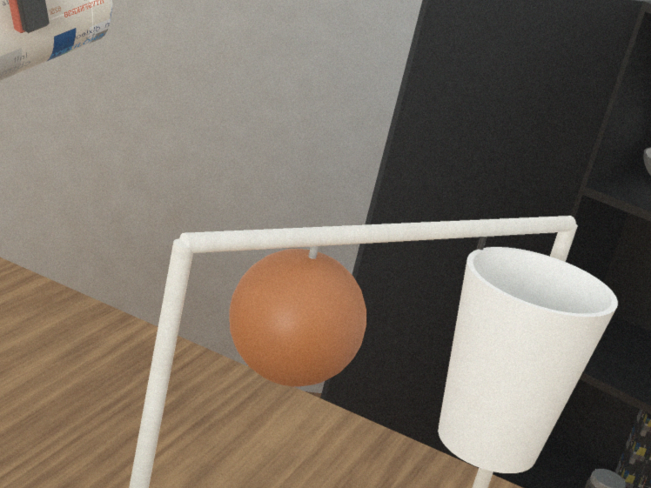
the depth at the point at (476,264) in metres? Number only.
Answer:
0.537
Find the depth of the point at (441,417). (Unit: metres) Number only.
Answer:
0.55
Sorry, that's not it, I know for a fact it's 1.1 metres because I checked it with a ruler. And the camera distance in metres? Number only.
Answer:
1.1
